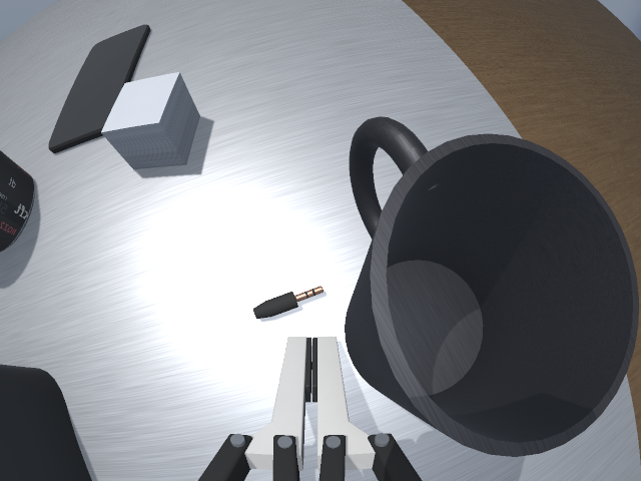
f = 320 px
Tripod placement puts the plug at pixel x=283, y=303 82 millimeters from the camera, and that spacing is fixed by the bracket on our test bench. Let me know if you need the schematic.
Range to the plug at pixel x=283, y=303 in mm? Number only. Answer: 82
